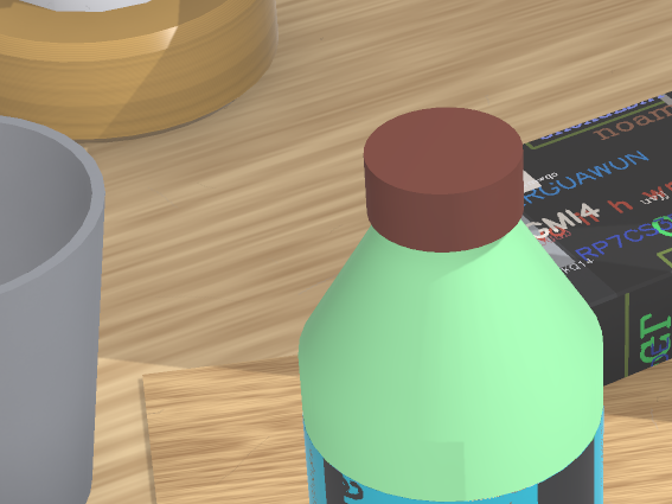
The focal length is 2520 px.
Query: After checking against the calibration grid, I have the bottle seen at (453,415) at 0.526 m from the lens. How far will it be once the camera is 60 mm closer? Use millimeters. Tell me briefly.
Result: That would be 466 mm.
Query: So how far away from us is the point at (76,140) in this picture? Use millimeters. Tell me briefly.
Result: The camera is 844 mm from the point at (76,140).
